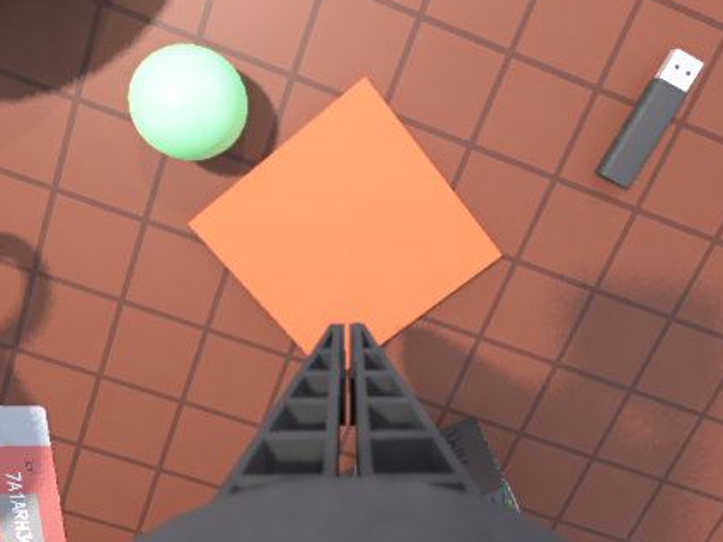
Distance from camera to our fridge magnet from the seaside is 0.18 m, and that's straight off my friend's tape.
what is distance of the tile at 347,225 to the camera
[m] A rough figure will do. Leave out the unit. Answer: 0.2
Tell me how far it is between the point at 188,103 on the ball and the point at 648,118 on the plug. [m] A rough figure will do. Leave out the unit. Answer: 0.17
